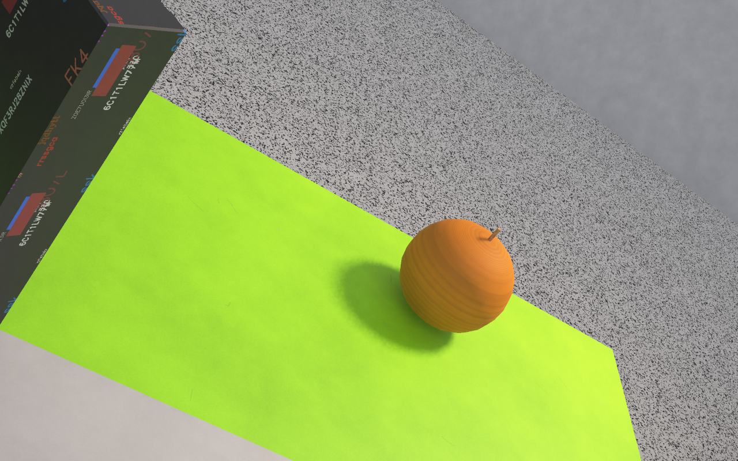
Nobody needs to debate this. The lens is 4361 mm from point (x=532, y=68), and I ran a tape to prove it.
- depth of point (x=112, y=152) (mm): 803
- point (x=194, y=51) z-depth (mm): 2890
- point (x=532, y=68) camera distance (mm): 4361
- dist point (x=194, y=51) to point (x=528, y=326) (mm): 2067
